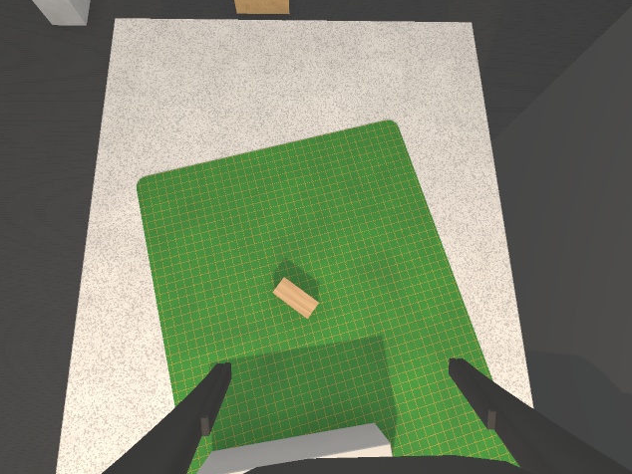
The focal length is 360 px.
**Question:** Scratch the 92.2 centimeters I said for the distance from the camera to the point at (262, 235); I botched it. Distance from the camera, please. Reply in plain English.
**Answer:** I'd say 45.4 centimeters.

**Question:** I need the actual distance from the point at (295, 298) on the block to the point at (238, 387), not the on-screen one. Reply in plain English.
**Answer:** About 11.9 centimeters.

